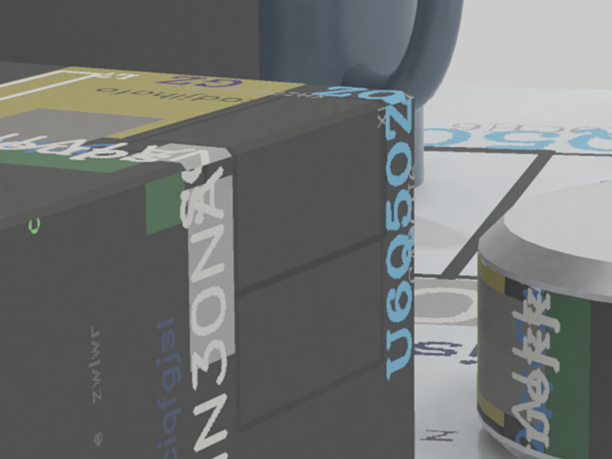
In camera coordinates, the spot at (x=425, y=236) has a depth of 623mm.
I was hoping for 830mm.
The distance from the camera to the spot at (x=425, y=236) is 623mm.
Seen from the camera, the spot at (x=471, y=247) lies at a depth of 612mm.
